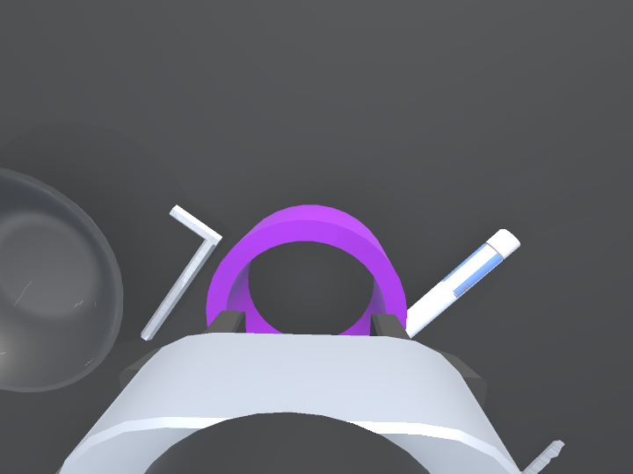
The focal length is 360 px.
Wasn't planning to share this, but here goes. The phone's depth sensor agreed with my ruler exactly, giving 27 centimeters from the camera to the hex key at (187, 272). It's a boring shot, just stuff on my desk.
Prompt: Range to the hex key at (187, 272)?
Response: 27 centimeters

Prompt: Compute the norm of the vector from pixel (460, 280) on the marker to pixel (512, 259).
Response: approximately 4.8 centimeters

